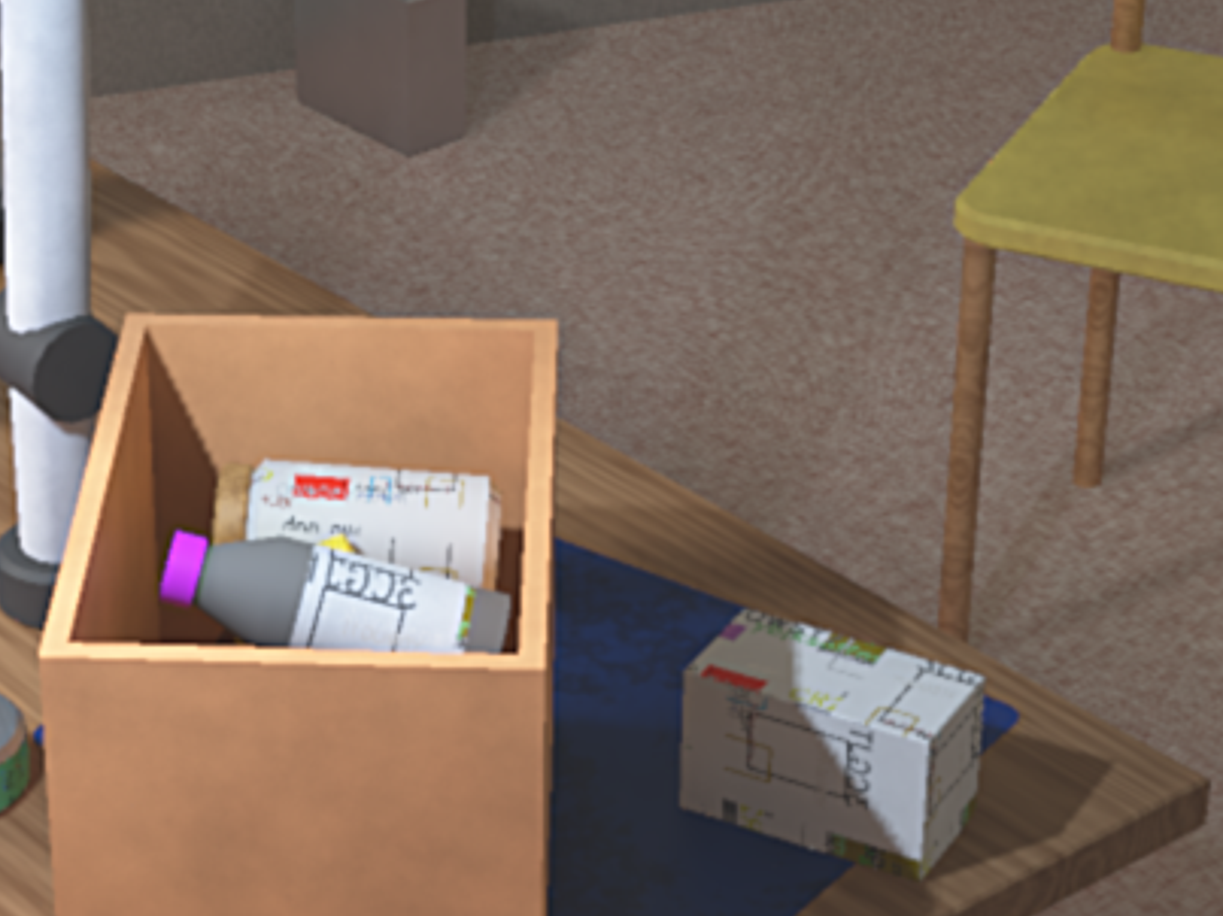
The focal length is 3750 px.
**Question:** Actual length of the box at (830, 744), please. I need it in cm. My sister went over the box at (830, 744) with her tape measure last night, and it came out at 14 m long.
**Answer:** Roughly 14 centimetres. The 14 m figure must have the wrong number or unit.

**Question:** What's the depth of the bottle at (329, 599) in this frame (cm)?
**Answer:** 154 centimetres

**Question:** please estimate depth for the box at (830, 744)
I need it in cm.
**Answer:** 169 centimetres

